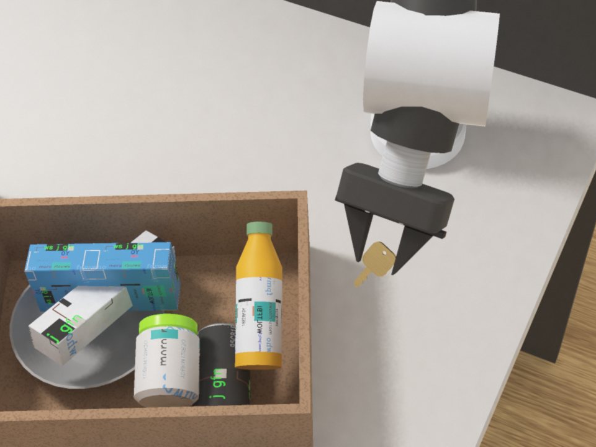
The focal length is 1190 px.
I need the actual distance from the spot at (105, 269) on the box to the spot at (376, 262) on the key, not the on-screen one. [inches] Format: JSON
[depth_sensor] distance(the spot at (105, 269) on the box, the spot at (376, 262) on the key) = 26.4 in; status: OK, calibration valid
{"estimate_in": 26.4}
